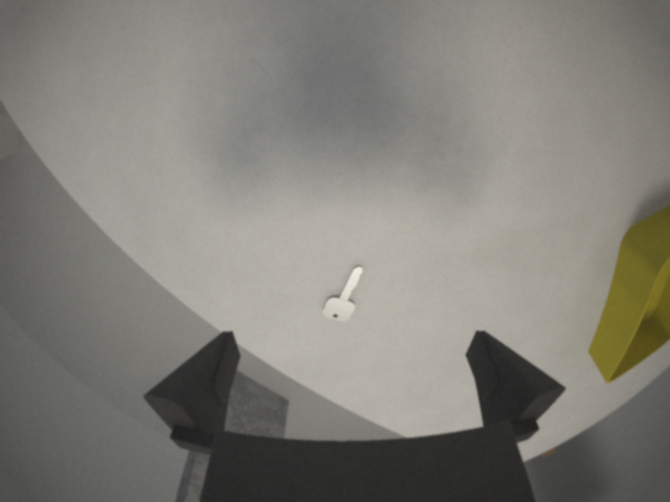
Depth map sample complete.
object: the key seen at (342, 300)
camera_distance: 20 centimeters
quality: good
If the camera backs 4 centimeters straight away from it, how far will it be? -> 24 centimeters.
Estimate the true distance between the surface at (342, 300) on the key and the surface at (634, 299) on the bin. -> 27 centimeters.
